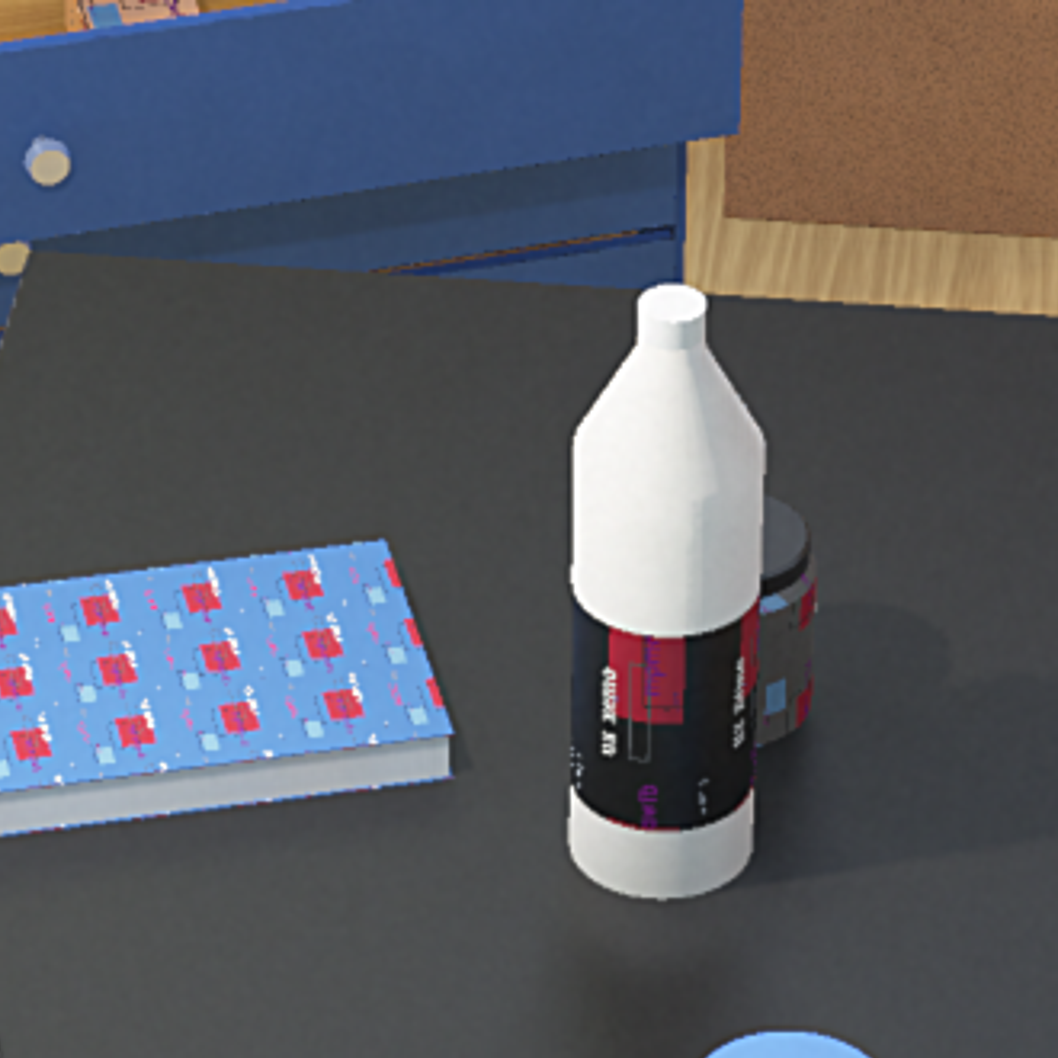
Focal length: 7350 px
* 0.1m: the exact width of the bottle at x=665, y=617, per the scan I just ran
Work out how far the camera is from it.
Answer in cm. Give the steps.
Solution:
Physical size ≈ 10.0 cm (as stated)
Opposite edges: (575, 589), (758, 593)
Size in the image = √((758 − 575)² + (593 − 589)²) = 183 px
Distance from the camera = focal length × physical size ÷ size in the image = 7350 × 10.0 ÷ 183 = 401.6 cm
